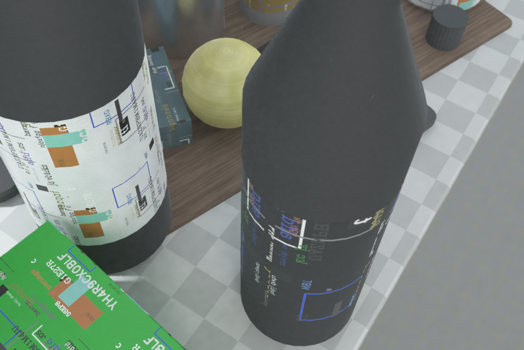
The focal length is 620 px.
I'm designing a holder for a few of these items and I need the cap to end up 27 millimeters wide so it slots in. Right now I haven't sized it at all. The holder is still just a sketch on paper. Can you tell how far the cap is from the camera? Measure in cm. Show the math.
True size: about 3.0 cm
Endpoints: (429, 21), (463, 33)
Size in the image = sqrt((463 - 429)^2 + (33 - 21)^2) = 36 px
Depth = focal length * true size / size in the image = 620 * 3.0 / 36 = 51.7 cm
